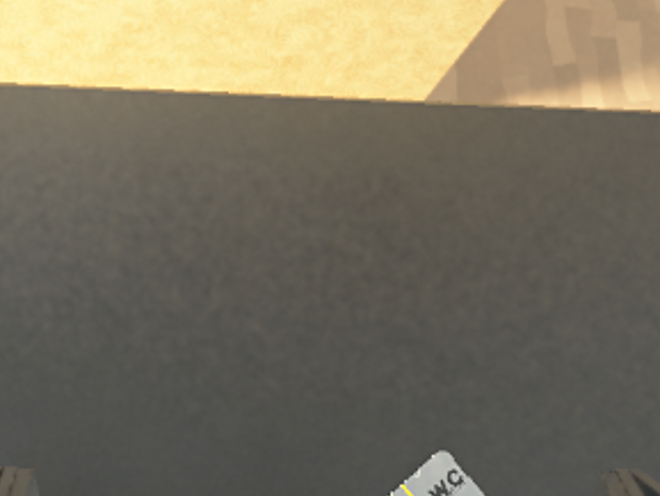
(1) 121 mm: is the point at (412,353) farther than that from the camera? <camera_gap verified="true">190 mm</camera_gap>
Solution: Yes
